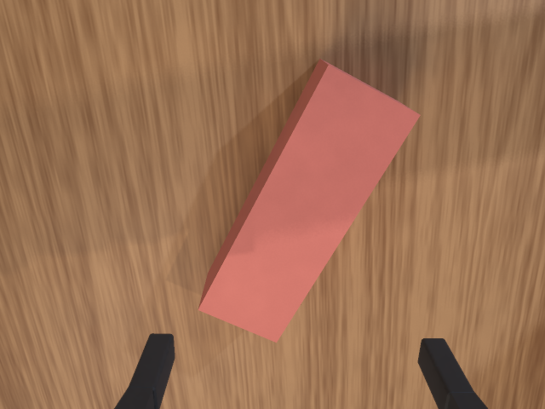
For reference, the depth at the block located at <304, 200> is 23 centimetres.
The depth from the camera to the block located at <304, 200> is 23 centimetres.
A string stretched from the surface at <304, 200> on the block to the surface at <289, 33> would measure 9 centimetres.
